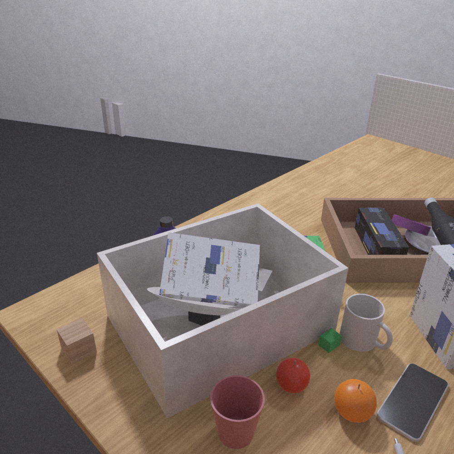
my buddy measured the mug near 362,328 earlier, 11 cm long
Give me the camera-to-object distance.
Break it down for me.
Actual size = 11.0 cm (given)
Edge pixels: (361, 293), (367, 350)
Apparent size = √((367 - 361)² + (350 - 293)²) = 57 px
Focal length ≈ 450 px
Depth = focal length · actual size / apparent size = 450 · 11.0 / 57 = 86.8 cm
